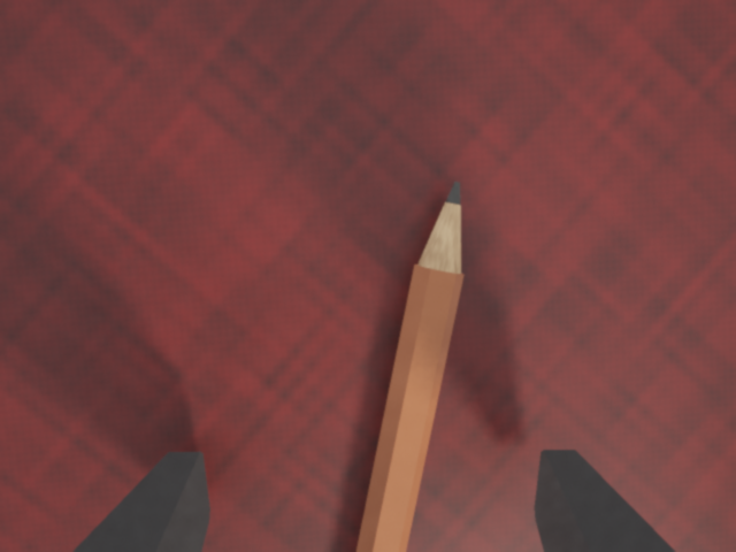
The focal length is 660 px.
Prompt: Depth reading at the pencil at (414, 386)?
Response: 122 millimeters

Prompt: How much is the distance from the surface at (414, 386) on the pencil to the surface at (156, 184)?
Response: 61 millimeters

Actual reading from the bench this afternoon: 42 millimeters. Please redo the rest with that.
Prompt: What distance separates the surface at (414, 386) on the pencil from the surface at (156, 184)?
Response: 42 millimeters

